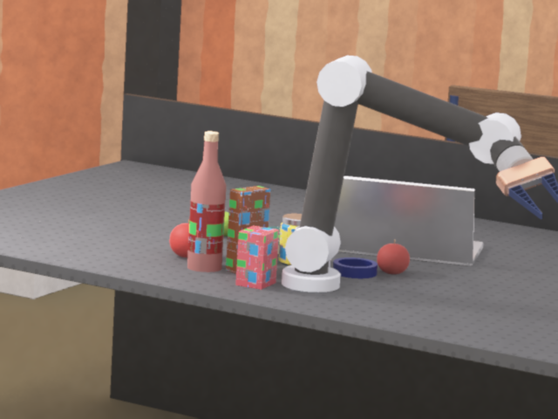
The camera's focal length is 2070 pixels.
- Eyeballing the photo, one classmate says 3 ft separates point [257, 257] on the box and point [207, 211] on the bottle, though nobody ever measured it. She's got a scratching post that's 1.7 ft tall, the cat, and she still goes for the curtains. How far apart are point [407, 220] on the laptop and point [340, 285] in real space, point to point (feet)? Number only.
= 1
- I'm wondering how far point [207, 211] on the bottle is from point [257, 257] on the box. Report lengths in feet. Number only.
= 0.6
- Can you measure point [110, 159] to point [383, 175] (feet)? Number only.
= 8.7
